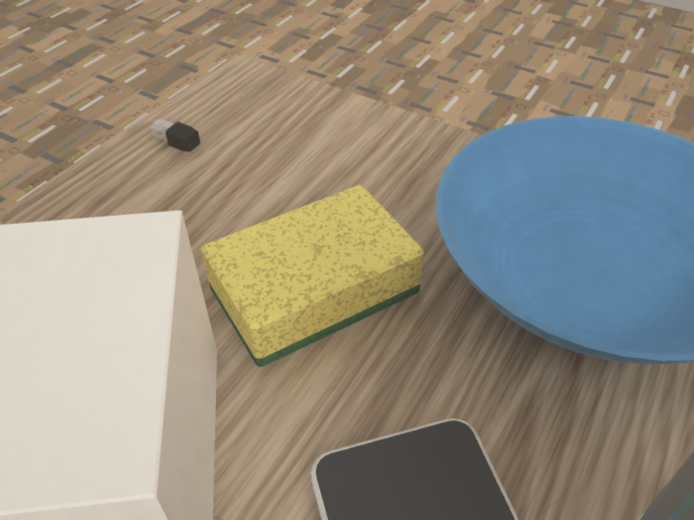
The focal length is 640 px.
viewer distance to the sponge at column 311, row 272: 31.3 cm
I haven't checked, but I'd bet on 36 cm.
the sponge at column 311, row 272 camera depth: 31.3 cm
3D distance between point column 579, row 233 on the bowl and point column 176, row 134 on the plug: 26.5 cm
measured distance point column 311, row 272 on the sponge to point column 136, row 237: 9.6 cm
